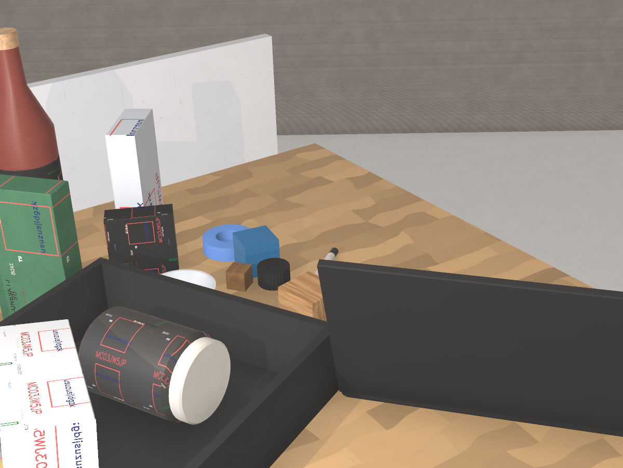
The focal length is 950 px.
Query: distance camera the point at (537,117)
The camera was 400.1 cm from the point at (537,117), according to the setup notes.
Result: 400.1 cm.
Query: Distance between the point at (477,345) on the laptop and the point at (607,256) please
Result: 236.8 cm.
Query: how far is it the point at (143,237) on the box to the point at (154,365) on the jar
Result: 30.8 cm.
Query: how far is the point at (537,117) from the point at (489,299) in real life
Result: 336.9 cm.
